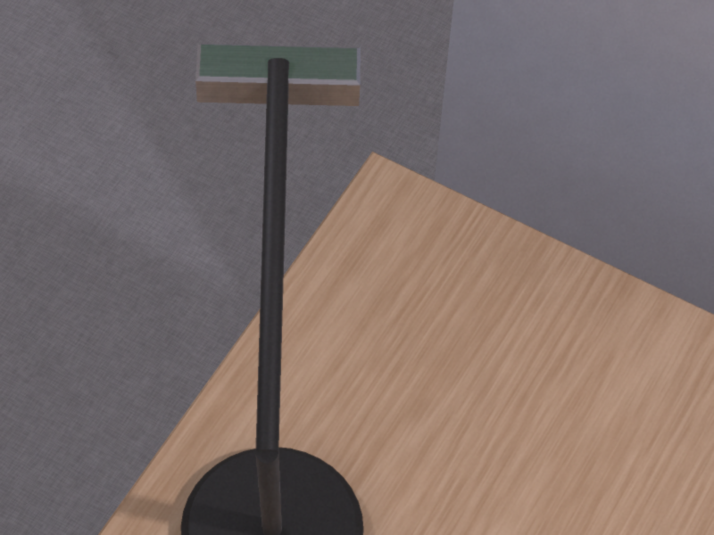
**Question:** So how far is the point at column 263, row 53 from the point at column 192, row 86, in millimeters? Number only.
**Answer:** 1543

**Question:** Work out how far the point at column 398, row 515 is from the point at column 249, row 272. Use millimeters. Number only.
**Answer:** 1233

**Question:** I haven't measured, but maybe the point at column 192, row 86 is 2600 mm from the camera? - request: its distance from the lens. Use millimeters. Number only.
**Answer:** 2637

